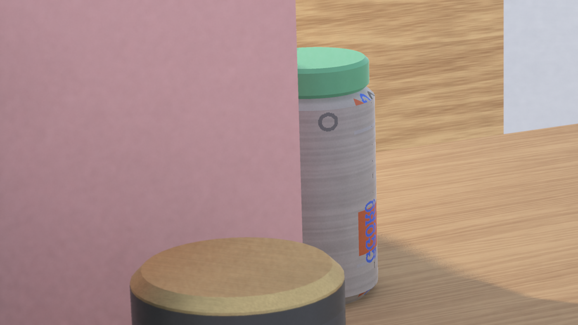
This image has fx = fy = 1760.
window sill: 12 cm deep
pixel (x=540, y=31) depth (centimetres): 536.2
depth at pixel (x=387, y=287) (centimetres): 91.7
